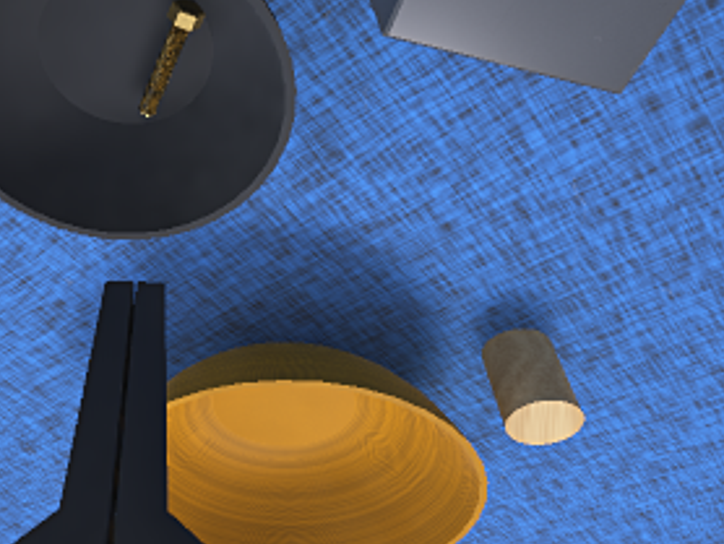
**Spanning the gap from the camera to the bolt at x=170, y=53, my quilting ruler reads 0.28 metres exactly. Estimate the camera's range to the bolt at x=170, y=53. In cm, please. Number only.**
28

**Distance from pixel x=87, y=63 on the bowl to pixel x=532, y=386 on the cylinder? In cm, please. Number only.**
29.4

